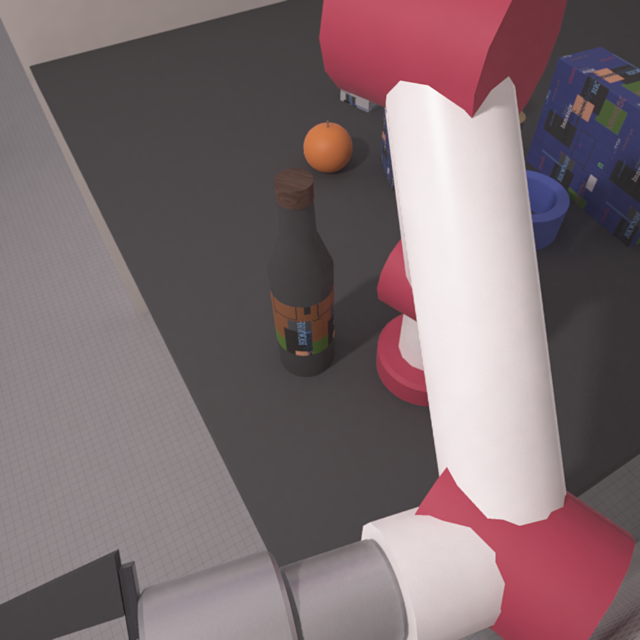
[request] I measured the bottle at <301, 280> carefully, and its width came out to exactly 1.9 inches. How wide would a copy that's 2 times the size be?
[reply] 3.8 inches.
